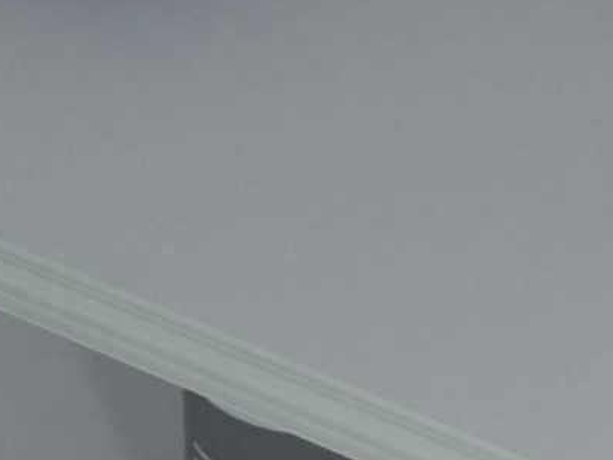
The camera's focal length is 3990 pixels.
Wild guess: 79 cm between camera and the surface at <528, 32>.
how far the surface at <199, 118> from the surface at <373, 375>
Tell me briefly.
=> Estimated: 7.3 cm.
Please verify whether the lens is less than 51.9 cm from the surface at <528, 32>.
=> No
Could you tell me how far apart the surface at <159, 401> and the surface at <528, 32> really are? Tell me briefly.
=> 40.8 cm
